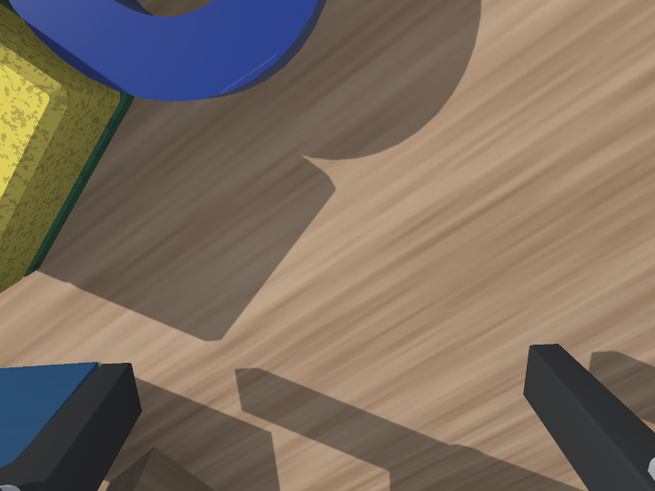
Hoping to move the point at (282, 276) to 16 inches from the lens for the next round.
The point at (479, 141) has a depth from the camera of 4 inches.
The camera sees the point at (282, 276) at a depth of 5 inches.
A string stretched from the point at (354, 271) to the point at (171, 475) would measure 3 inches.
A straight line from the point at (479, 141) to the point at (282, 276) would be 2 inches long.
